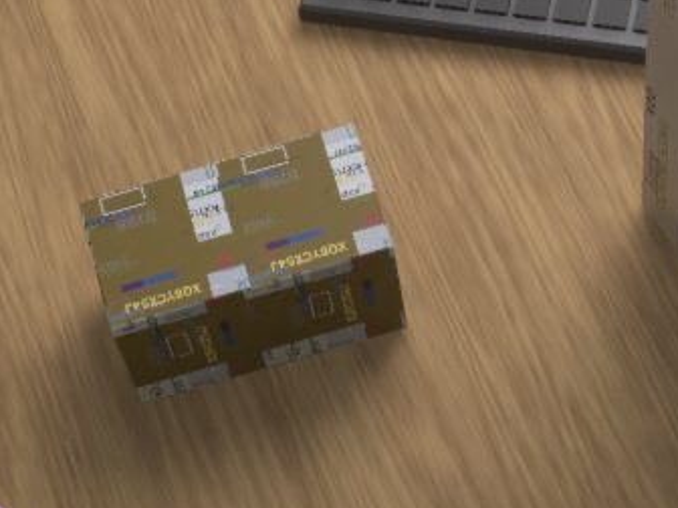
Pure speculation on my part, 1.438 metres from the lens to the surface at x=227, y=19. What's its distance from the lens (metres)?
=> Depth: 1.052 metres.
